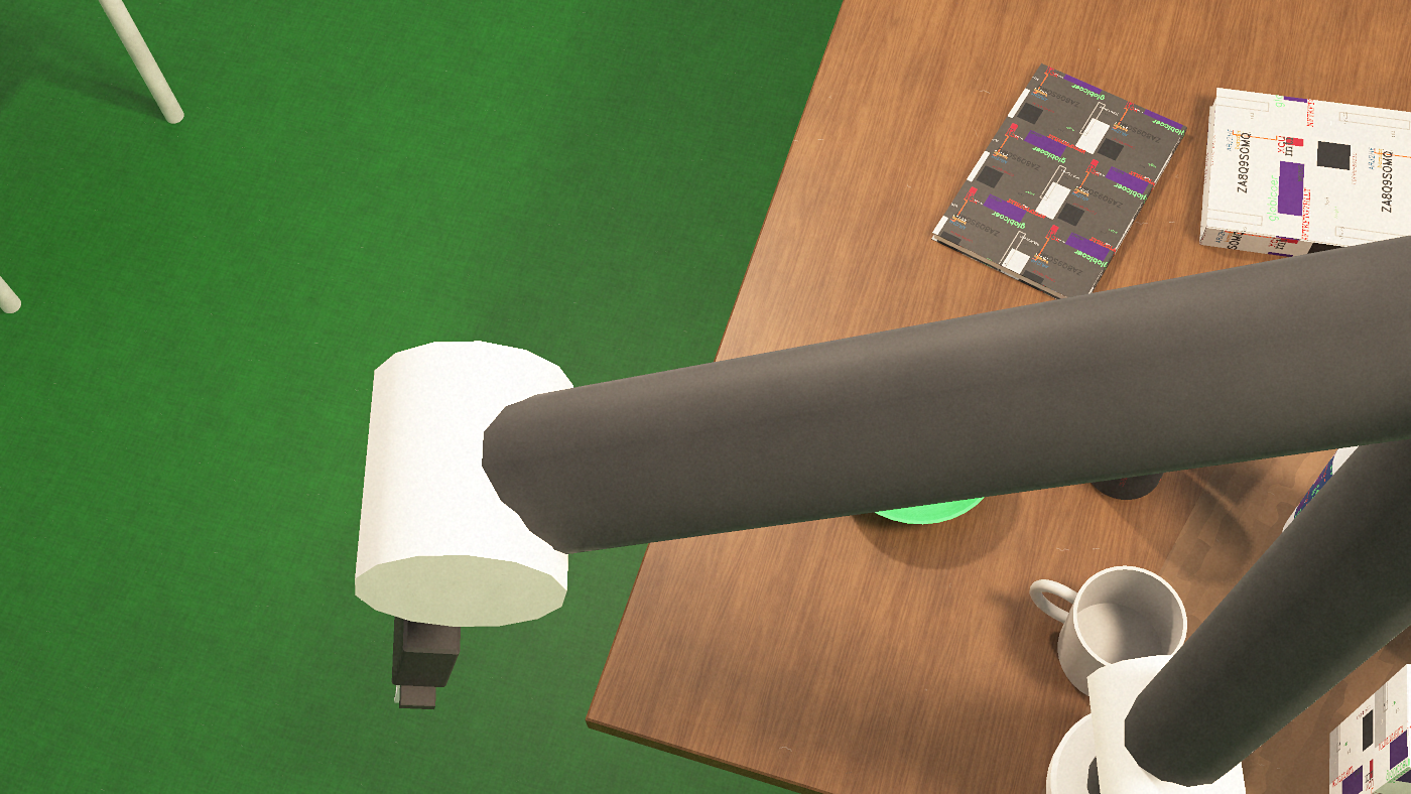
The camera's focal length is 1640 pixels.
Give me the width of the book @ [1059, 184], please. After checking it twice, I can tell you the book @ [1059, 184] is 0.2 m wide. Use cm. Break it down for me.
Physical size = 20.0 cm (your figure)
There's nothing to calculate: the width is 20.0 cm.
